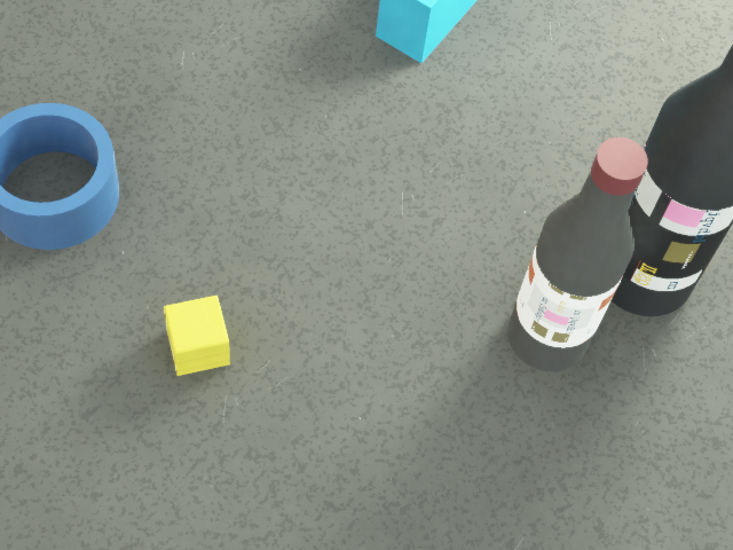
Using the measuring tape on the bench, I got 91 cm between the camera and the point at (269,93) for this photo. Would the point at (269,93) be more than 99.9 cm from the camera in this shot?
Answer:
no
